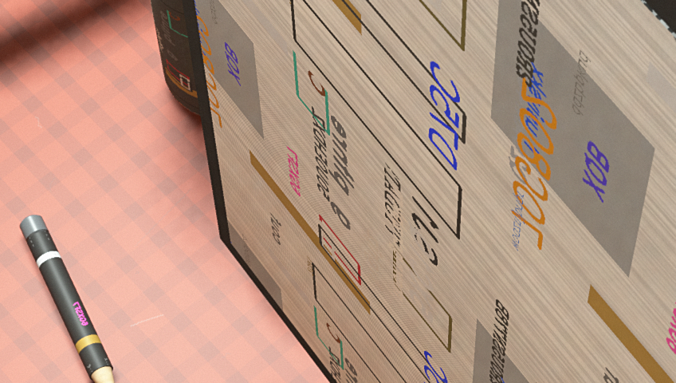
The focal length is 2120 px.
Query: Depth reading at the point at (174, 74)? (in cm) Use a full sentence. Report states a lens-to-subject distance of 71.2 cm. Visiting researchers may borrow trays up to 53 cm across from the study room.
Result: Measured from the camera, the point at (174, 74) is 71.2 cm away.
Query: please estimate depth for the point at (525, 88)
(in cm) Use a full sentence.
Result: The point at (525, 88) has a depth from the camera of 35.5 cm.
